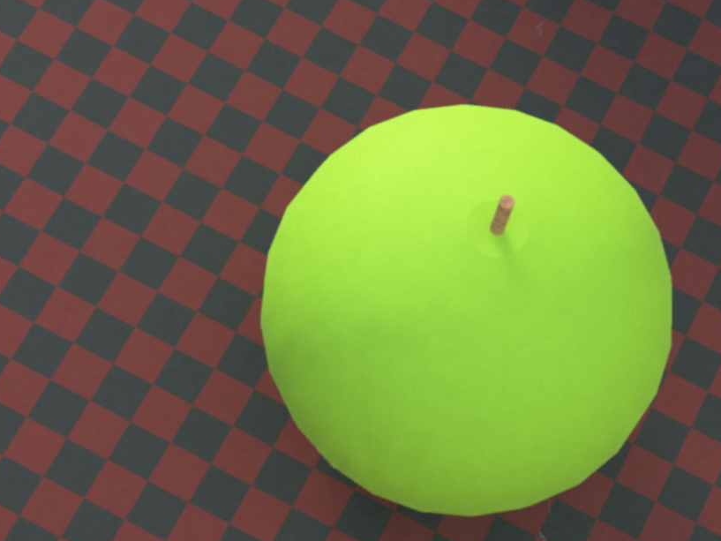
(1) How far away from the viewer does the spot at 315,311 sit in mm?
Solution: Roughly 359 millimeters.
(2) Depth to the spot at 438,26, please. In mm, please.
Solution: Close to 447 millimeters.
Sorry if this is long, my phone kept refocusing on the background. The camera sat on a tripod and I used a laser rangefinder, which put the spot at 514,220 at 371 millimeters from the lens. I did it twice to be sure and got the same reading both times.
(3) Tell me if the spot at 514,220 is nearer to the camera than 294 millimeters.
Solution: no
